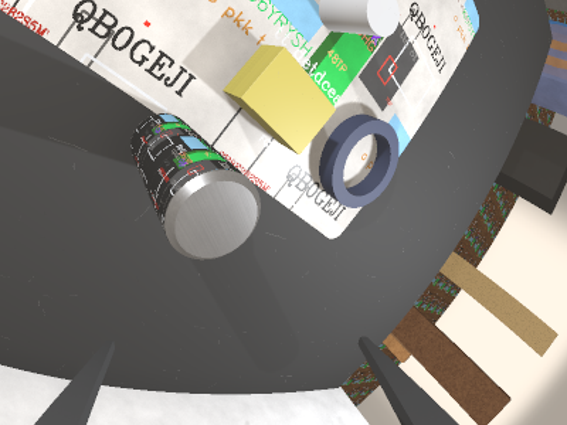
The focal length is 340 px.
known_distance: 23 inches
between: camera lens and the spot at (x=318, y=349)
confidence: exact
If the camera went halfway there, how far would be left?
That would be 11.5 inches.
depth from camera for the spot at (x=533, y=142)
71.8 inches from the camera.
